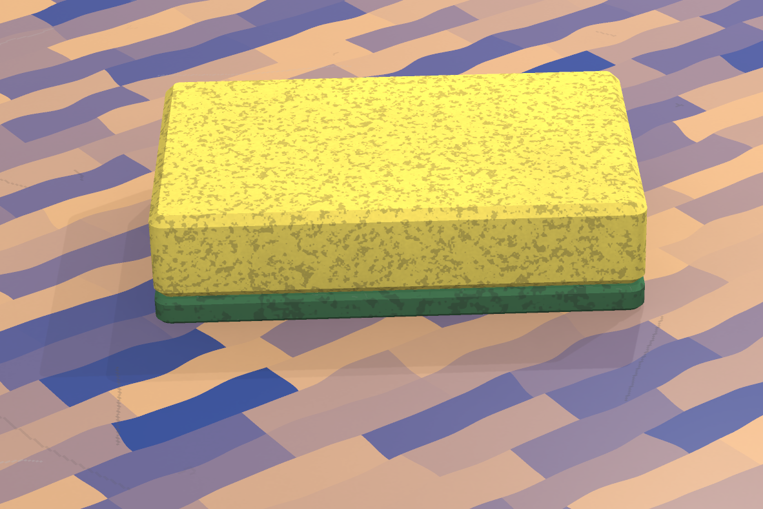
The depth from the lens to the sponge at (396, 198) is 0.541 m.
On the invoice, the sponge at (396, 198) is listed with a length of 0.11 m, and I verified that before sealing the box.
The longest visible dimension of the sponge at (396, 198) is 0.11 m.
